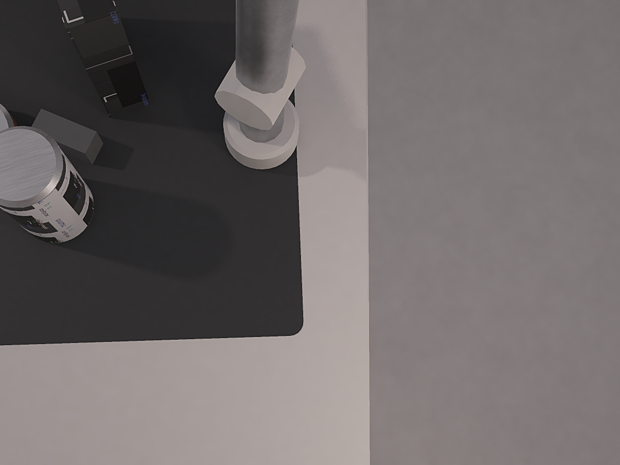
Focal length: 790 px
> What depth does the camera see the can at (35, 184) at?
The camera is 23.5 inches from the can at (35, 184).
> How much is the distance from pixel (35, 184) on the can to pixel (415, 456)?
Roughly 37 inches in a straight line.
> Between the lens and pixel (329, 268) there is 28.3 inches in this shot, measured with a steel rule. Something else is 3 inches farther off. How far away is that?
That comes to 31.3 inches.
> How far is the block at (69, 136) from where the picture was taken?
27.8 inches.
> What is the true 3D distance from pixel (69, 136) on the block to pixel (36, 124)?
Straight line: 1.3 inches.
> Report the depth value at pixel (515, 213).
Depth: 57.6 inches.
